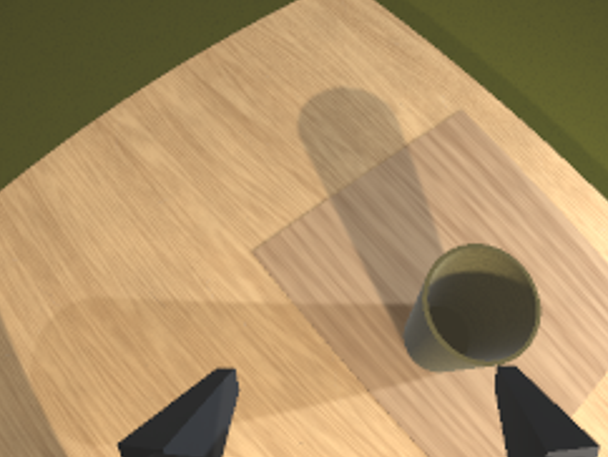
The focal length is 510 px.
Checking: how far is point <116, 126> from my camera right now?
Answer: Approx. 431 millimetres.
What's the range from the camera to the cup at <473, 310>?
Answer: Approx. 354 millimetres.
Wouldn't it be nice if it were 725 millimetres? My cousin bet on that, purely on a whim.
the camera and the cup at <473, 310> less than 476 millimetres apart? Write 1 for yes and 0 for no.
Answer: 1
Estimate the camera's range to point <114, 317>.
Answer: Approx. 362 millimetres.
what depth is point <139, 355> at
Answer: Approx. 352 millimetres.
